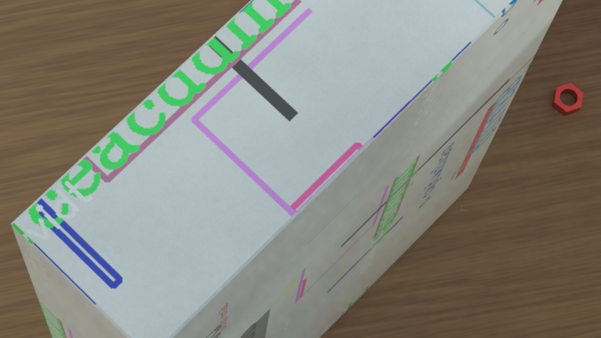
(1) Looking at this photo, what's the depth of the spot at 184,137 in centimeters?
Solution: About 53.1 cm
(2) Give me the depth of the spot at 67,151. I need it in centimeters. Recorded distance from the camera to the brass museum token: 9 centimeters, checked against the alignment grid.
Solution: About 84.4 cm
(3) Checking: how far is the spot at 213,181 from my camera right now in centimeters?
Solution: About 52.8 cm
